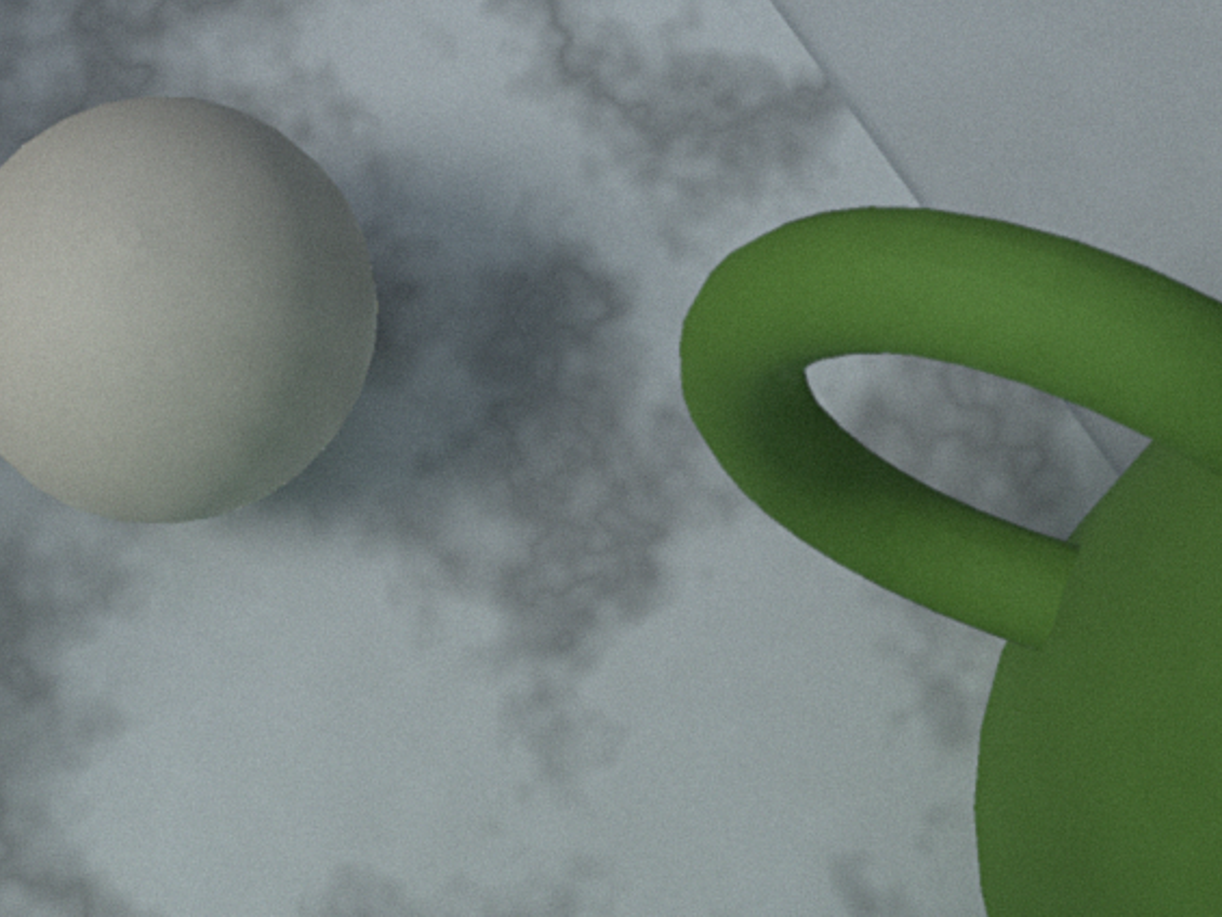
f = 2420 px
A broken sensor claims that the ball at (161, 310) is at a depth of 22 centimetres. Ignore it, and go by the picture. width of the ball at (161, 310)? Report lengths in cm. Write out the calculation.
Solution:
Distance from the camera ≈ 22.1 cm
Edge pixels: (8, 462), (312, 157)
Size in the image = √((312 - 8)² + (462 - 157)²) = 431 px
Actual size = distance from the camera × size in the image / focal length = 22.1 × 431 / 2420 = 3.9 cm
